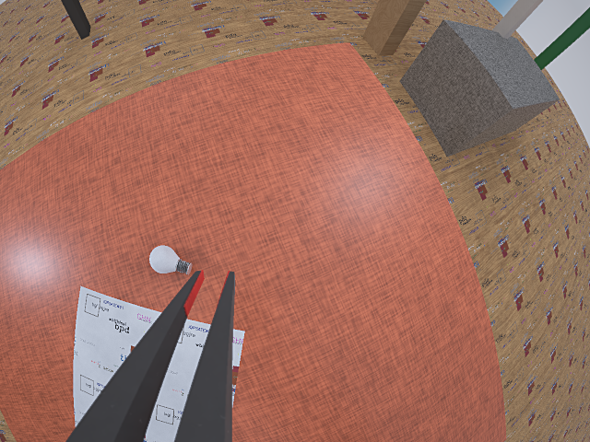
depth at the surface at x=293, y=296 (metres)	0.283
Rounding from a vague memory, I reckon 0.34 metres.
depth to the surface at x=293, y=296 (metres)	0.283
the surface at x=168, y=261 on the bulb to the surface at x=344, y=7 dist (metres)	1.89
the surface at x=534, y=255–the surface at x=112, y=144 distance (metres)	1.95
